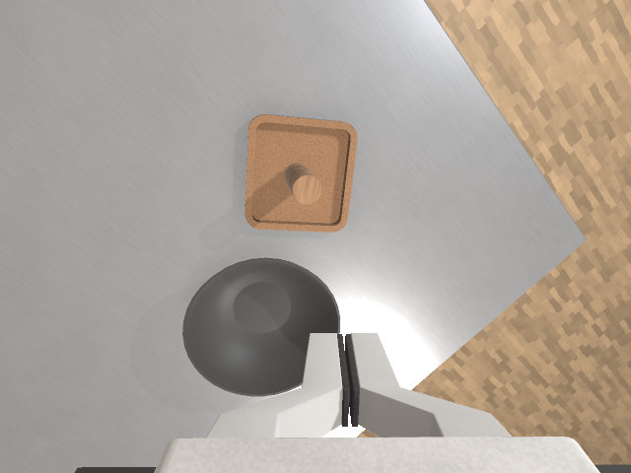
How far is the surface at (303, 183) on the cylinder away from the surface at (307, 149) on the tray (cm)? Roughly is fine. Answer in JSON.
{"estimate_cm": 9}
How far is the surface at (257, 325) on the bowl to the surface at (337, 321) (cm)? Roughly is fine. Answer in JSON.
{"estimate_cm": 11}
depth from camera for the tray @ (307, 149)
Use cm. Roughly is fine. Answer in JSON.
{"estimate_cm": 46}
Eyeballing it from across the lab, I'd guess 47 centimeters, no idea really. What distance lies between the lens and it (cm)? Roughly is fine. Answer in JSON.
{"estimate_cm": 46}
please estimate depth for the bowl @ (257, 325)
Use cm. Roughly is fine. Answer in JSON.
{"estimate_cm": 52}
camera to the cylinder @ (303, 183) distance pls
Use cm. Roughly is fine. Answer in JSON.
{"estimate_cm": 39}
